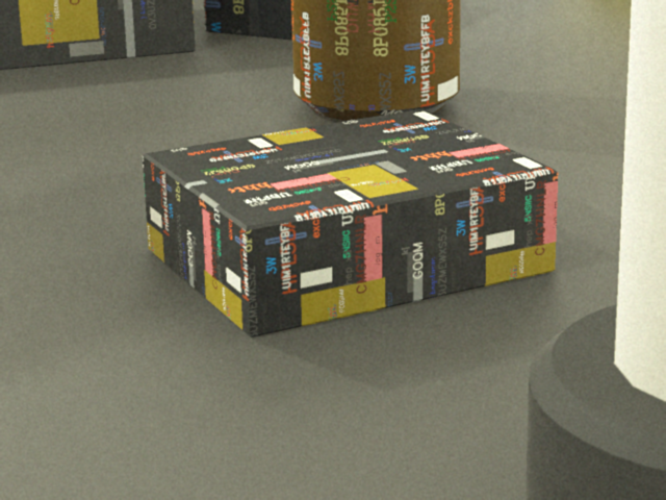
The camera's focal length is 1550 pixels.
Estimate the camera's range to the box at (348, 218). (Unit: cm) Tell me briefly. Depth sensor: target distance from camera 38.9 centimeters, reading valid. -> 38.9 centimeters from the camera.
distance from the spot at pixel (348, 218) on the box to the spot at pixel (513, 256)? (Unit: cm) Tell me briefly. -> I get 5.3 centimeters.
